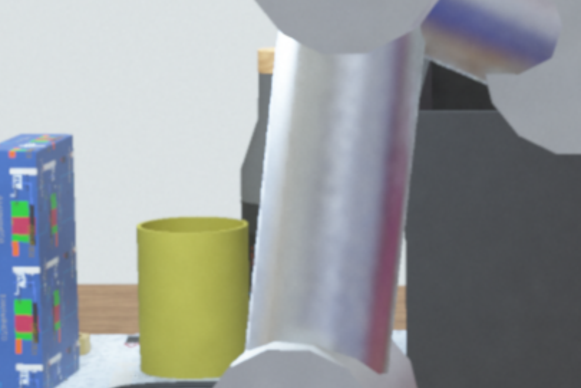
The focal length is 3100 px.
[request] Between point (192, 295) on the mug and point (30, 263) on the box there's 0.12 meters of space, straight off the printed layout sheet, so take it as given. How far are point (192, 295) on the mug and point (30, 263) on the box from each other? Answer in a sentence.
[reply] I'll go with the given 0.12 meters.
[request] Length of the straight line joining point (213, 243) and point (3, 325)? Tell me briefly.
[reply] Straight line: 0.15 meters.
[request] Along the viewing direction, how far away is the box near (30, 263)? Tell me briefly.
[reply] 2.07 meters from the camera.
